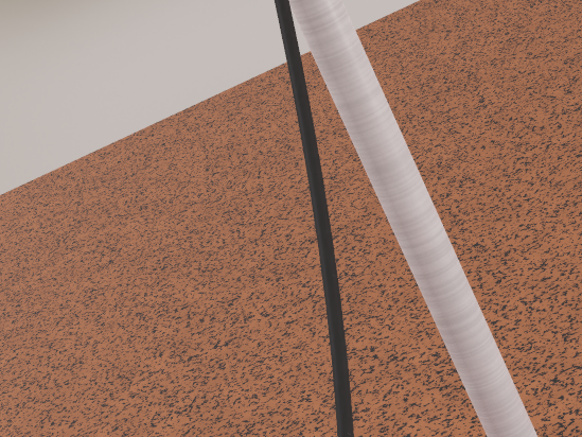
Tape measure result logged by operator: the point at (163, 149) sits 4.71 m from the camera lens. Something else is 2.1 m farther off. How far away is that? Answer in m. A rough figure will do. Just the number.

6.81

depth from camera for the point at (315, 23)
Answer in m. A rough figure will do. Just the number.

0.67

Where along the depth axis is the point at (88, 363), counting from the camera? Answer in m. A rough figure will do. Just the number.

3.6

